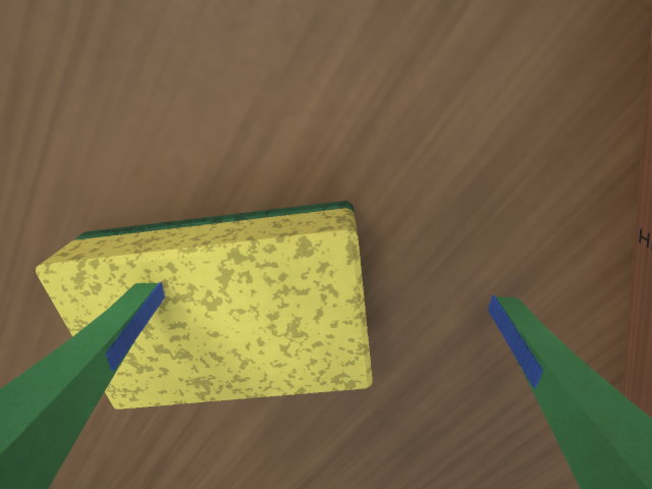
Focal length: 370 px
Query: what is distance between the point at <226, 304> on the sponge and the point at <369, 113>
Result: 7.5 cm
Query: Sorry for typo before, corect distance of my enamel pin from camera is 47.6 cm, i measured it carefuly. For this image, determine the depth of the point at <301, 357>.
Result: 12.7 cm
